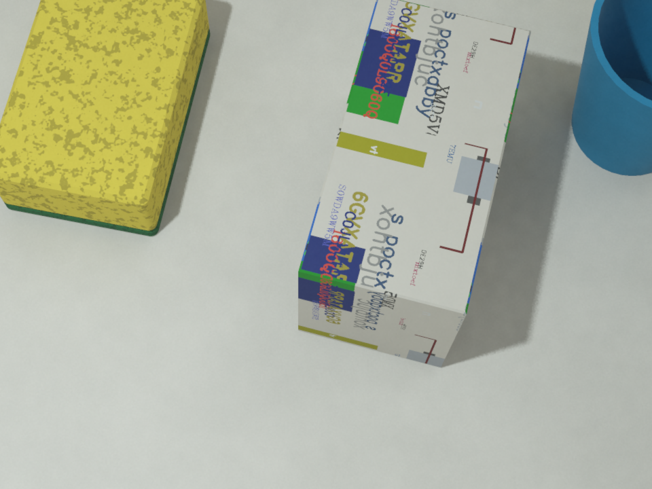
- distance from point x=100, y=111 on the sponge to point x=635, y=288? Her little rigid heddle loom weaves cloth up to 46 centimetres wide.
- 24 centimetres.
